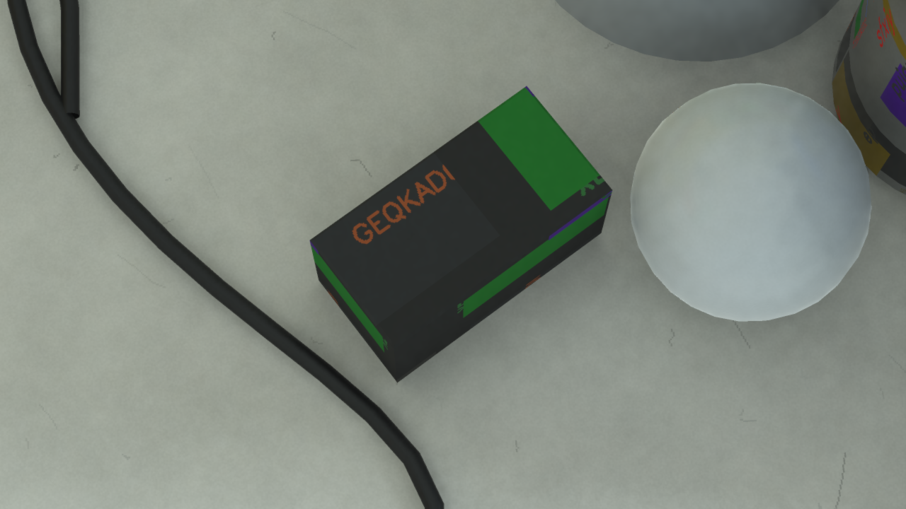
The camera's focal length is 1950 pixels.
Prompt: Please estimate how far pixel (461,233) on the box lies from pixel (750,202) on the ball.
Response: Approximately 7.9 cm.

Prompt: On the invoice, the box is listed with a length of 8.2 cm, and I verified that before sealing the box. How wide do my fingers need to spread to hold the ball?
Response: Approximately 6.5 cm.

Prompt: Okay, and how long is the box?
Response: 8.2 cm.

